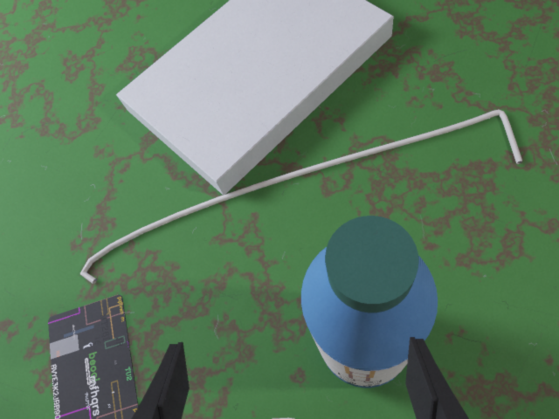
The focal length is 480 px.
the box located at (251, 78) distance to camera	37 centimeters
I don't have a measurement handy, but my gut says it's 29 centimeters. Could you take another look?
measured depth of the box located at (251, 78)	37 centimeters
